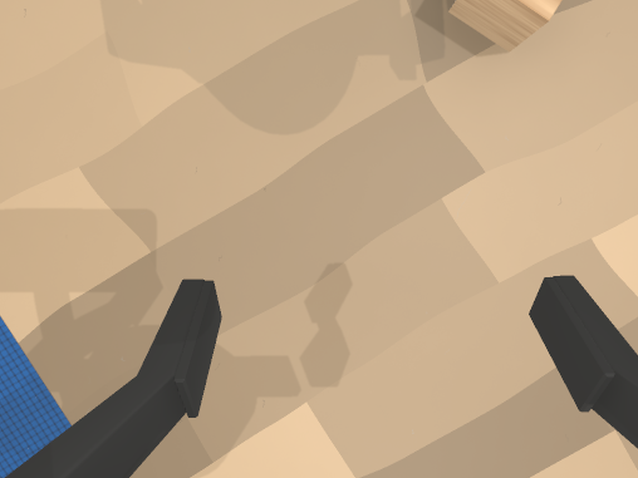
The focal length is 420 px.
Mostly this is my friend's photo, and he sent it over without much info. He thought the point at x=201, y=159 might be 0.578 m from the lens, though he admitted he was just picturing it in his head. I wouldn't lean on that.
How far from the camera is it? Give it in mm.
Roughly 210 mm.
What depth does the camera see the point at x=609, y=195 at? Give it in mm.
Roughly 213 mm.
